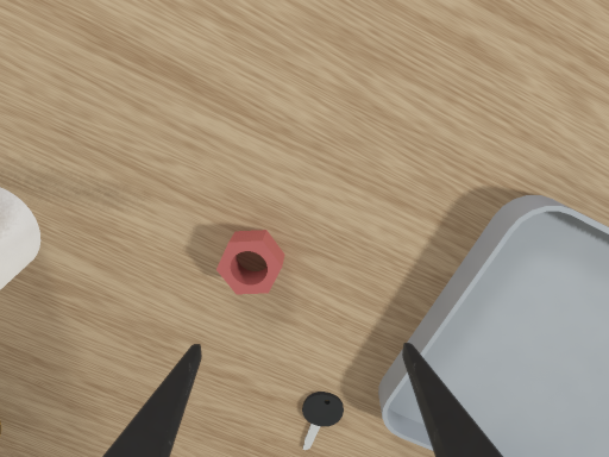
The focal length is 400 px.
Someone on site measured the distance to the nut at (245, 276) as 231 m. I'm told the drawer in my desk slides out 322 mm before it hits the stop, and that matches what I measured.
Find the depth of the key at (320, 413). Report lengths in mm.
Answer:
271 mm
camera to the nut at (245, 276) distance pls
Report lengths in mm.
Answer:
Roughly 231 mm. The 231 m figure must have the wrong number or unit.
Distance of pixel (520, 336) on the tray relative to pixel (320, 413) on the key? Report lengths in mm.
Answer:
138 mm
